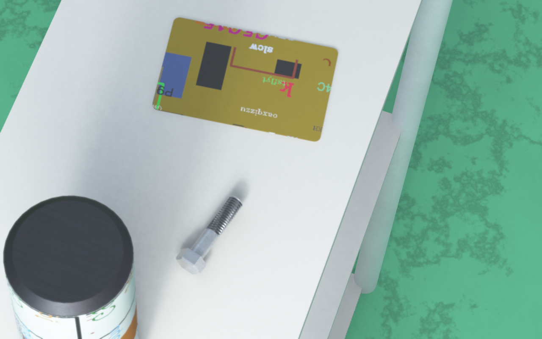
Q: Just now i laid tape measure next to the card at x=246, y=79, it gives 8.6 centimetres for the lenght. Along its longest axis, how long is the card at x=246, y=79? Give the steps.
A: Real span ≈ 8.6 cm (from the question)
So the length is 8.6 cm.
